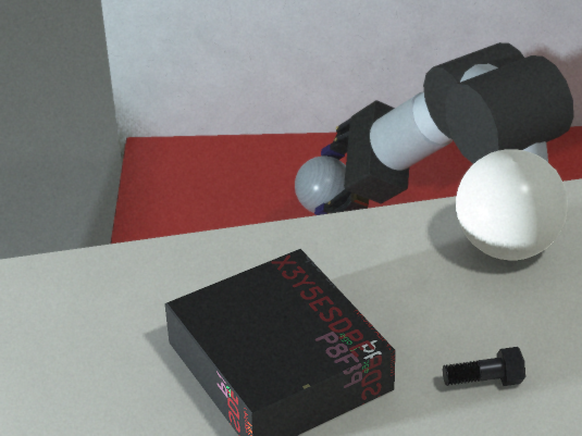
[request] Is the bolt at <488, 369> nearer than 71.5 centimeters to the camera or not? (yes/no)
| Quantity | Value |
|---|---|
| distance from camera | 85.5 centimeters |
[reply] no
